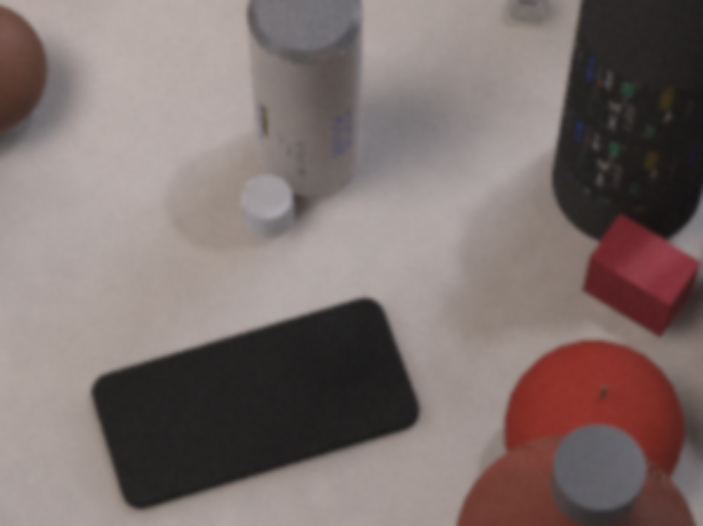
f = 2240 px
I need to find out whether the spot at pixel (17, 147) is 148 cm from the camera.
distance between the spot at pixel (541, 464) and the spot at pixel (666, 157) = 30.1 cm
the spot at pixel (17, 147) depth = 114.2 cm
